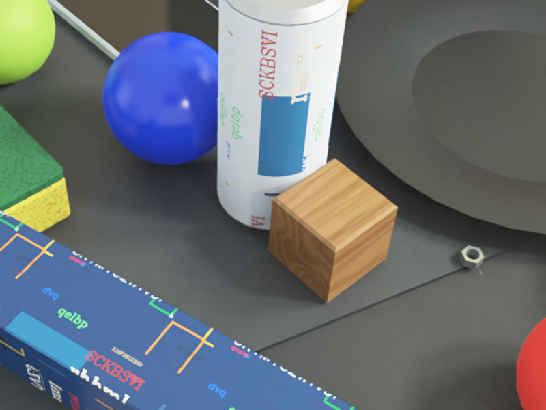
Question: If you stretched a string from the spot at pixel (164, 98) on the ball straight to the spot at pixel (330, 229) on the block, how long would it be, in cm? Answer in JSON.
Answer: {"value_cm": 10.2}

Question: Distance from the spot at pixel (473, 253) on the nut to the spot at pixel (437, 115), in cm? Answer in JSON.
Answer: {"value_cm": 9.6}

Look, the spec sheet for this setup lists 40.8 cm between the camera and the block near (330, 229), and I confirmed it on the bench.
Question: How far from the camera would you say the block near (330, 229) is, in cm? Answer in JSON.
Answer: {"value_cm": 40.8}

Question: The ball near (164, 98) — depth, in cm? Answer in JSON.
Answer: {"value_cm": 43.6}

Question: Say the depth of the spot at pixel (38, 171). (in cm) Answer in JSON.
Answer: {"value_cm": 43.1}

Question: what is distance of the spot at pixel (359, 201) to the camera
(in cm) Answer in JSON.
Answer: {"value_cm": 42}

